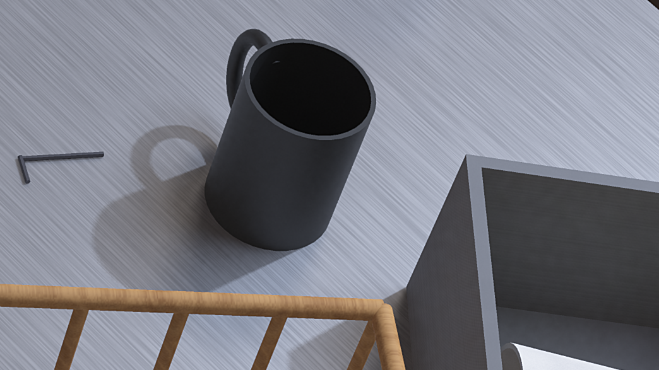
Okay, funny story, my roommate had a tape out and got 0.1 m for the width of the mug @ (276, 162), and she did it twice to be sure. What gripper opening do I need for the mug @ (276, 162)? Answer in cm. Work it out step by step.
Physical span: about 10.0 cm (your figure)
No estimate is needed, so the answer is 10.0 cm.
